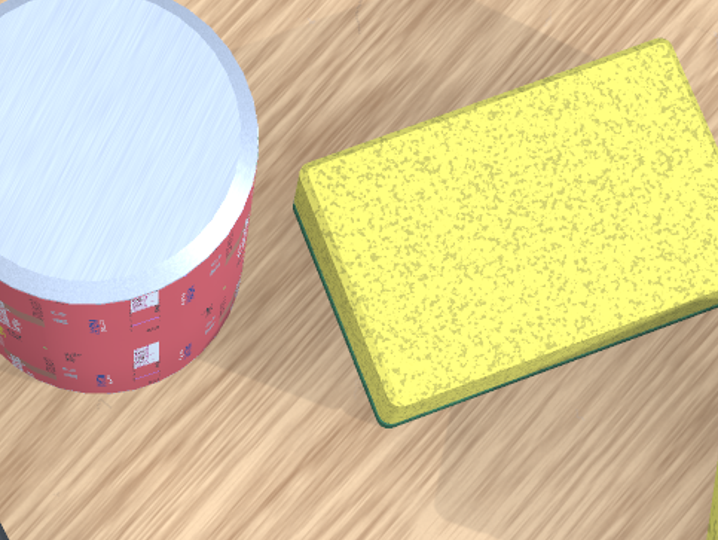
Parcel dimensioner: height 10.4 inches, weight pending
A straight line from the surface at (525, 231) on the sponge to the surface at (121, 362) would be 4.2 inches long.
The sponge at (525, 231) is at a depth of 22.8 inches.
